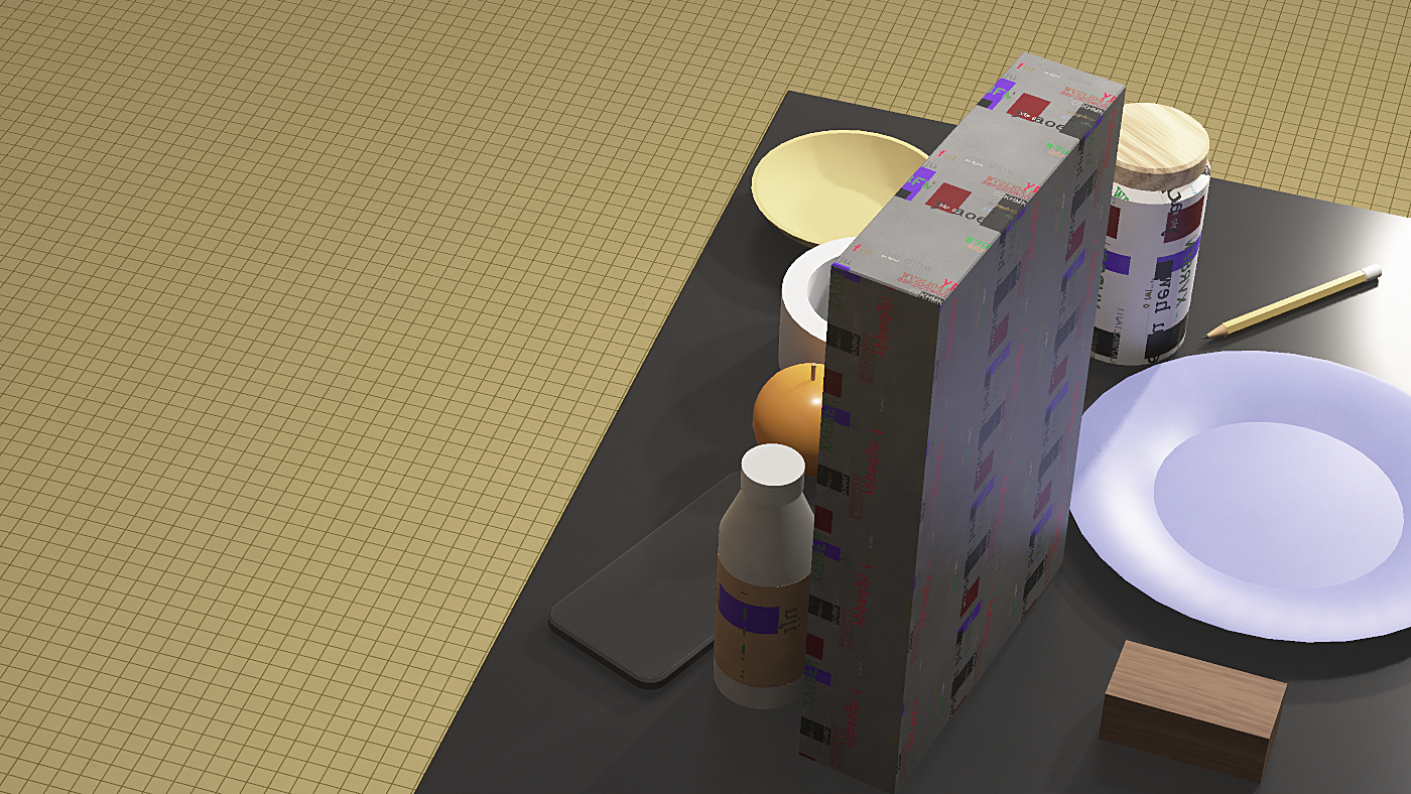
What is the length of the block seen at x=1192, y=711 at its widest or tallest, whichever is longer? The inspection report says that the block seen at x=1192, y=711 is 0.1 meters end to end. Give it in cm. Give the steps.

True size = 10.0 cm (given)
So the length is 10.0 cm.
